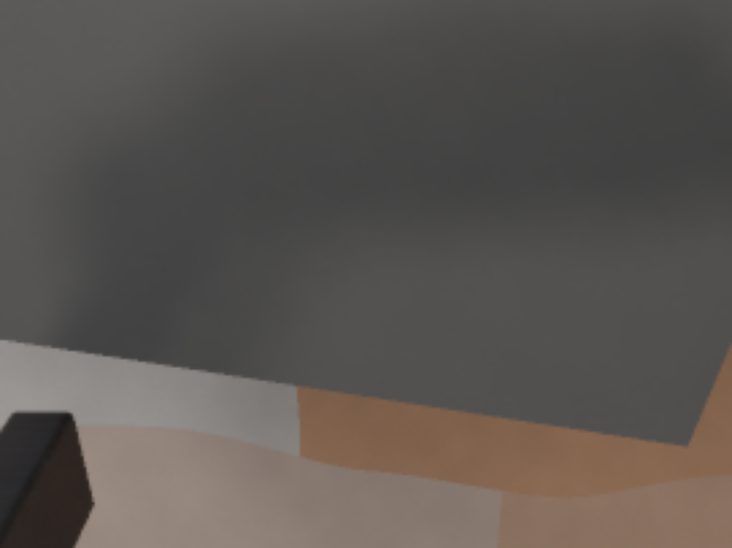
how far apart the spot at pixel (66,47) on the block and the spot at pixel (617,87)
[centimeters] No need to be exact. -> 5cm
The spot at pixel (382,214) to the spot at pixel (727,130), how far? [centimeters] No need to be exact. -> 3cm
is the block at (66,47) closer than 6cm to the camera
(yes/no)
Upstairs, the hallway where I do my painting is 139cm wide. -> no
